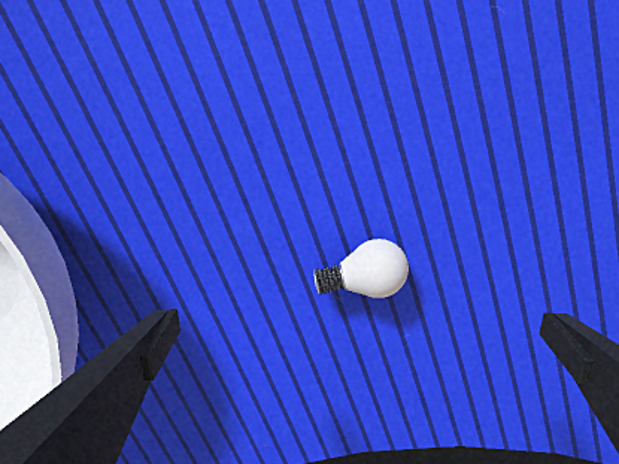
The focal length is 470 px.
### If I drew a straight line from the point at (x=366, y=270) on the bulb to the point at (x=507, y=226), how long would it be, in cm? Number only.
6.7

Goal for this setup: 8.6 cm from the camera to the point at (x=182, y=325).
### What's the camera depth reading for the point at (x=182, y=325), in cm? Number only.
21.8

